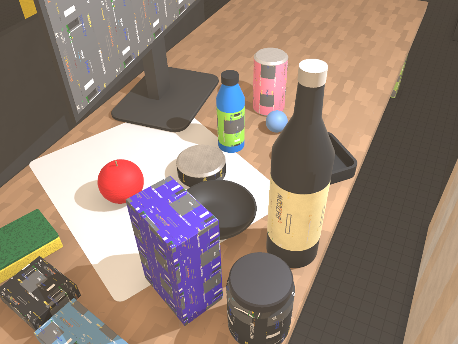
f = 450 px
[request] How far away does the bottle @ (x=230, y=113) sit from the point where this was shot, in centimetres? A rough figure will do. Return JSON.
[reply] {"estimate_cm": 77}
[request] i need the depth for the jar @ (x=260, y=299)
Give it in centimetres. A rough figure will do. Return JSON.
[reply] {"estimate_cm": 49}
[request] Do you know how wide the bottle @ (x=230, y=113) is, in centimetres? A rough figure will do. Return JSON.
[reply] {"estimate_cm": 5}
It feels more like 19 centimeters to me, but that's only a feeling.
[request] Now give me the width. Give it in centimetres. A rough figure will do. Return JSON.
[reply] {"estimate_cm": 5}
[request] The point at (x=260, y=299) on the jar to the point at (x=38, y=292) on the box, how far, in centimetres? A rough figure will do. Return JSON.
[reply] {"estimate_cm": 30}
